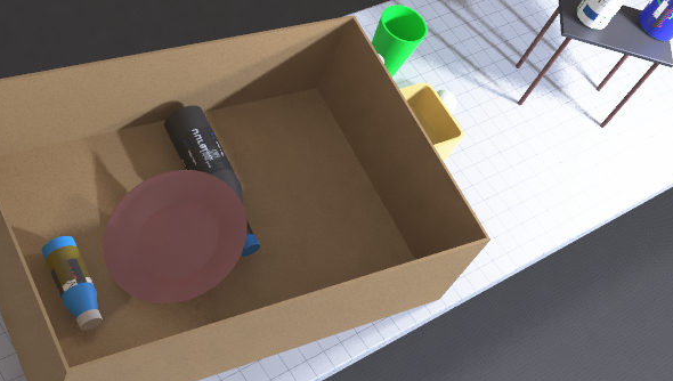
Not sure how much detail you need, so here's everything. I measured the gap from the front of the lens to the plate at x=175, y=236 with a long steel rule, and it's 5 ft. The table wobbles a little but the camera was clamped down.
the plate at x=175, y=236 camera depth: 5 ft
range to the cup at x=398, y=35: 6 ft
